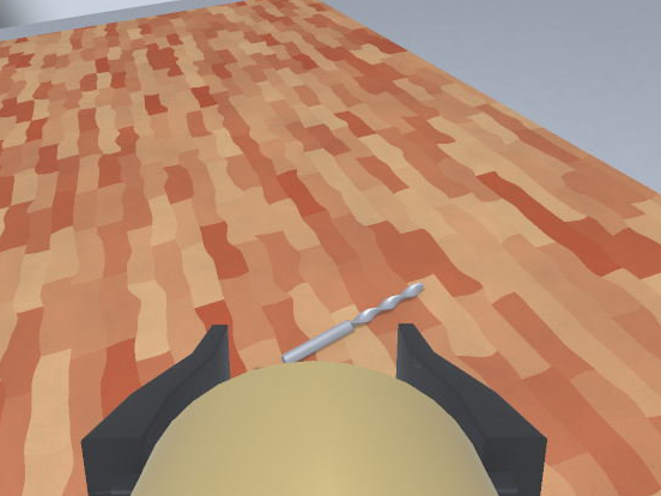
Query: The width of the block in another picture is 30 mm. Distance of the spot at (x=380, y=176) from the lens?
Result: around 302 mm
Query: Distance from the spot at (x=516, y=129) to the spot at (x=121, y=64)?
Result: around 415 mm
